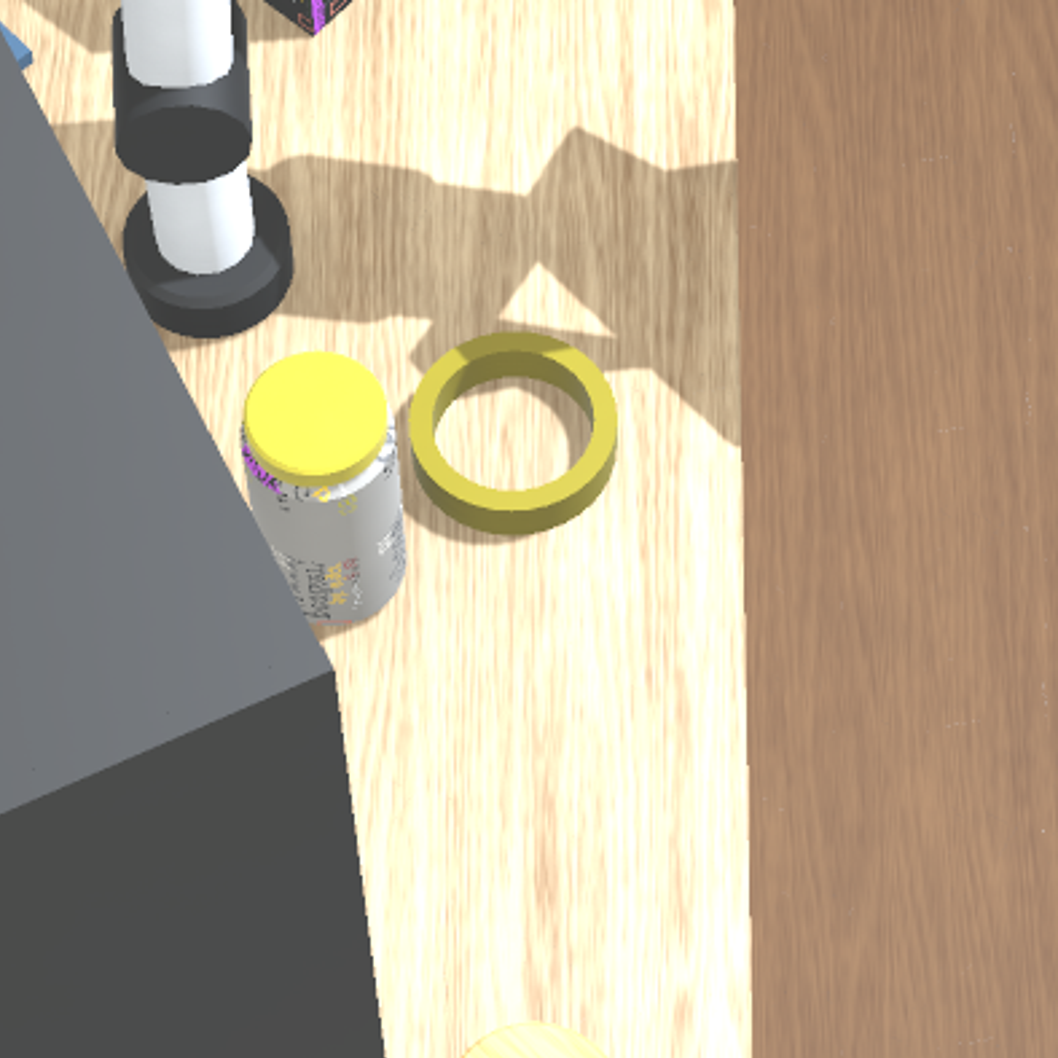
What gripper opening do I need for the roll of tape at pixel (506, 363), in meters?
0.1 meters

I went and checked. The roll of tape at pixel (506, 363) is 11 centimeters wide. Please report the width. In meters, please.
0.11 meters

